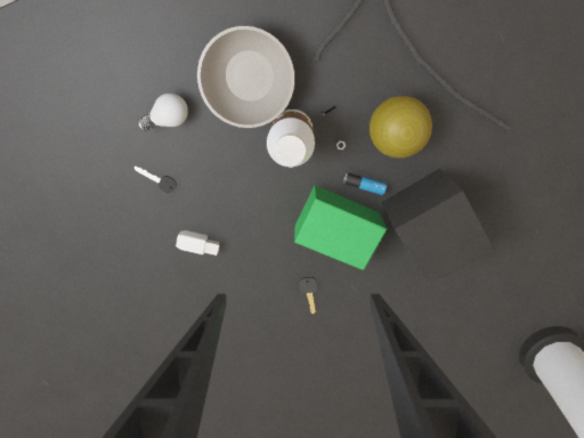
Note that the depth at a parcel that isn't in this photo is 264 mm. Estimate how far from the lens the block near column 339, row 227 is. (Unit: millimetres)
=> 512
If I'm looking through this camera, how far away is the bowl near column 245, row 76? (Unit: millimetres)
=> 498
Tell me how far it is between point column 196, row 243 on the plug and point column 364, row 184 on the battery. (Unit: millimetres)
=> 222
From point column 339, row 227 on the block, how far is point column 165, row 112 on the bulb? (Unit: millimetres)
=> 231
